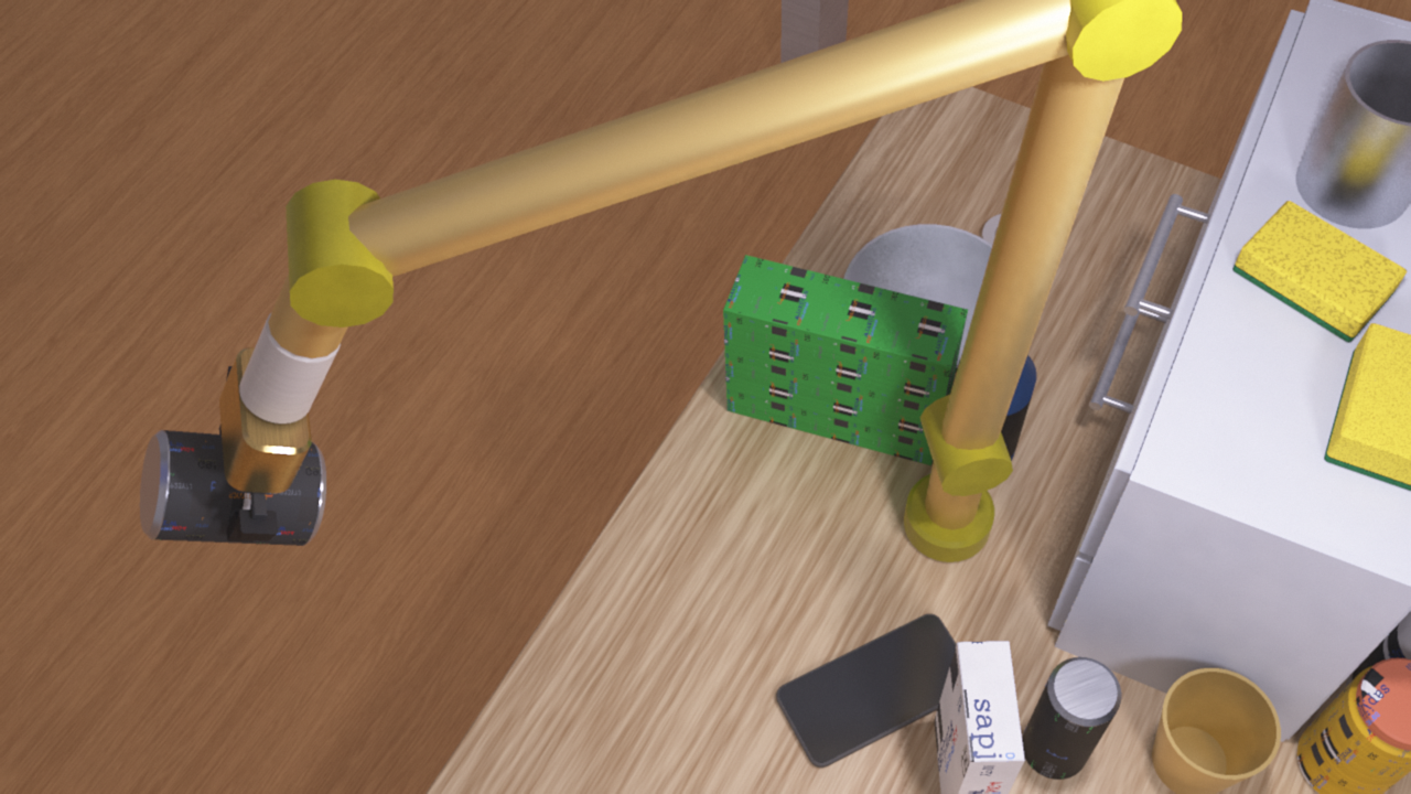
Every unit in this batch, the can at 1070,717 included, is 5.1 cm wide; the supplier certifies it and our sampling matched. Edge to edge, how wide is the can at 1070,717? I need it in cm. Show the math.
Real size ≈ 5.1 cm (as stated)
Answer: 5.1 cm
